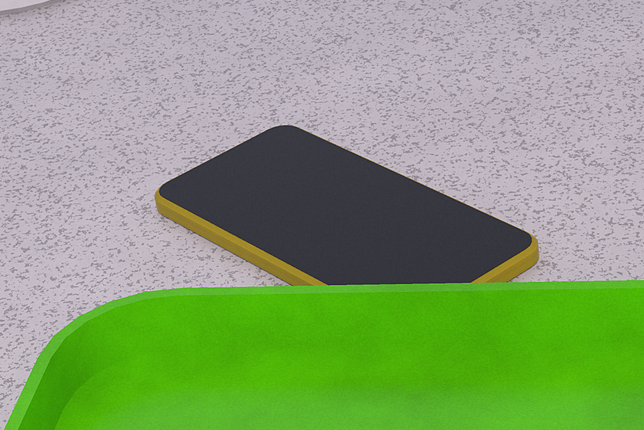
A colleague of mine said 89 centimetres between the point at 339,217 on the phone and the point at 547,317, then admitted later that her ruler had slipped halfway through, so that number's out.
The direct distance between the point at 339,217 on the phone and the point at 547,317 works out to 10.9 centimetres.
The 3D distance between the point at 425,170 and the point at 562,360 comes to 14.3 centimetres.
